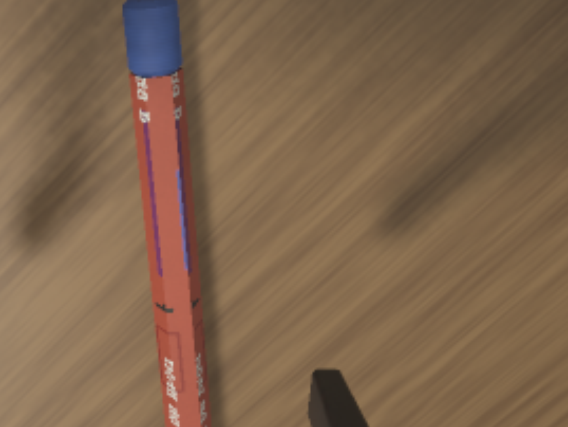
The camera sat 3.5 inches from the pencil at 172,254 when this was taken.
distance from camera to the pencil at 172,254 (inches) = 3.5
